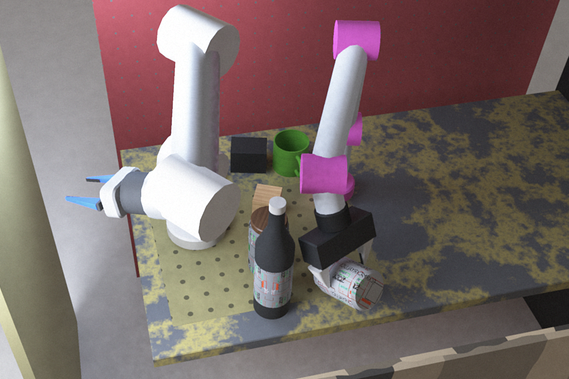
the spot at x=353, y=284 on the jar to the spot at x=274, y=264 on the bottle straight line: 0.5 feet
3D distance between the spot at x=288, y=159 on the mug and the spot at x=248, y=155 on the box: 0.3 feet
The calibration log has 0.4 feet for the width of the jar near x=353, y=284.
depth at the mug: 6 feet
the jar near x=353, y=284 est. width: 0.4 feet
